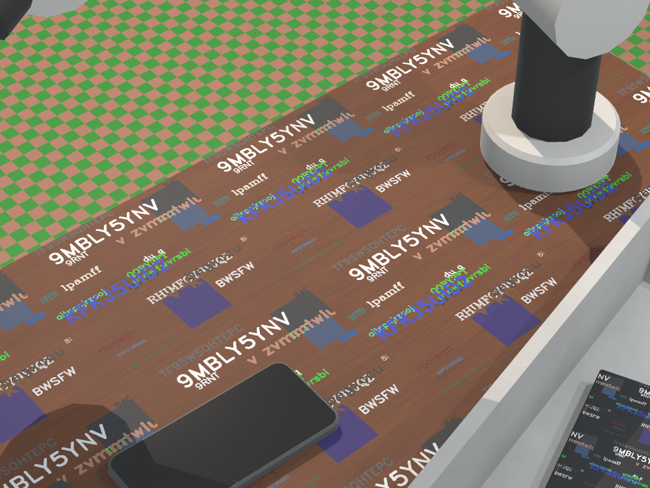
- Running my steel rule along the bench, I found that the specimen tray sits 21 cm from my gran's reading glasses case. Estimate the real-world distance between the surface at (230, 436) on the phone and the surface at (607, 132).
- Approximately 39.1 cm.
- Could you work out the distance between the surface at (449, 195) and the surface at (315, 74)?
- Approximately 111.7 cm.
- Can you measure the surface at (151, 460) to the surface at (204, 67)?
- Approximately 135.6 cm.
